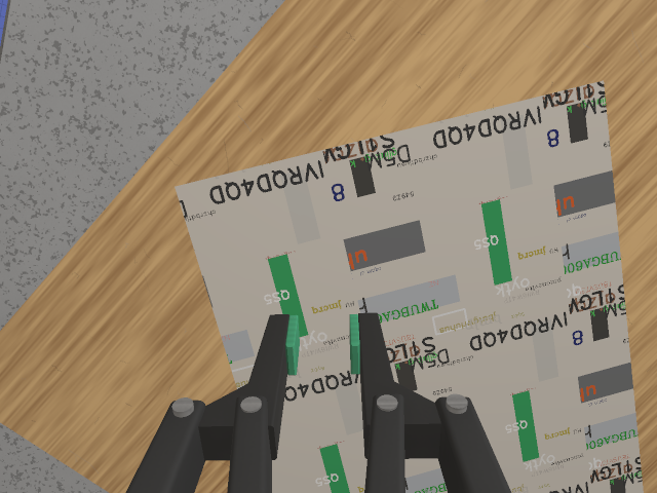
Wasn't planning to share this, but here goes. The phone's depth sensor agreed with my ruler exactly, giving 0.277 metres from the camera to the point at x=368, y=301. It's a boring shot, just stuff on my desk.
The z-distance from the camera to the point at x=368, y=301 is 0.277 metres.
